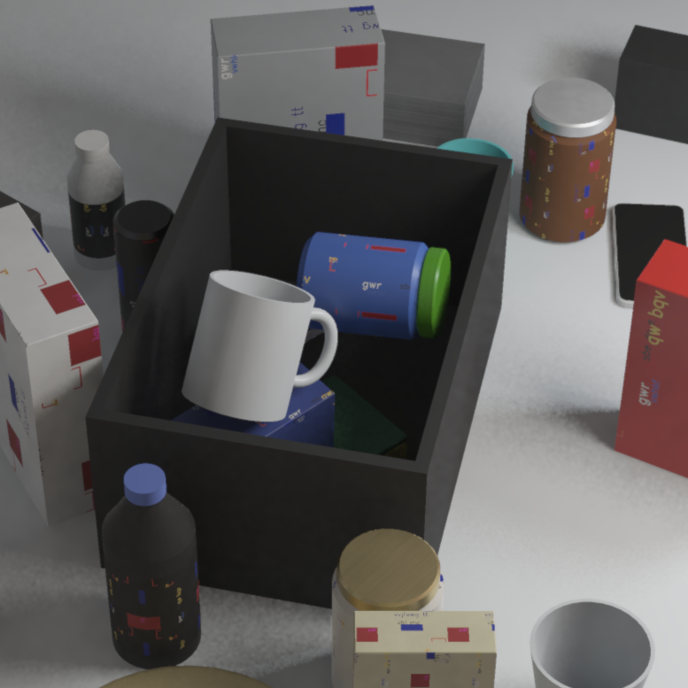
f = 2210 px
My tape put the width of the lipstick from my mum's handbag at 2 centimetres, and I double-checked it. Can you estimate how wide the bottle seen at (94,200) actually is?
5 centimetres
